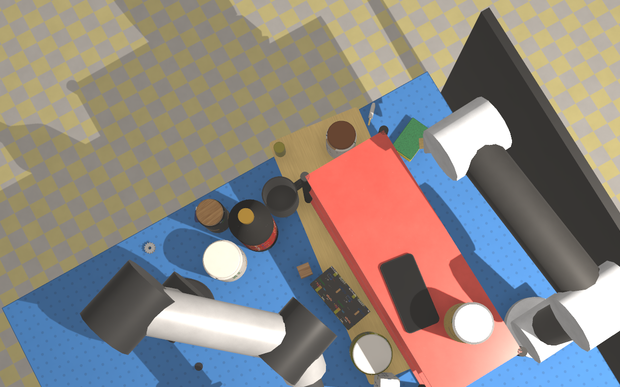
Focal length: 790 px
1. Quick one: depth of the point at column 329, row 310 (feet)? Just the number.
5.9
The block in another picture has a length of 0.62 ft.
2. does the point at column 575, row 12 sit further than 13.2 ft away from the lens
no
